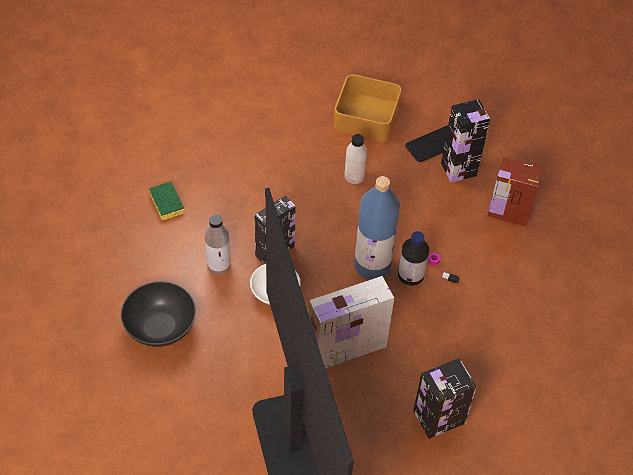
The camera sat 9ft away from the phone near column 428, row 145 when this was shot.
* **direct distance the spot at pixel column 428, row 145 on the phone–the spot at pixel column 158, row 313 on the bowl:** 3ft
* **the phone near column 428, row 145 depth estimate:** 9ft
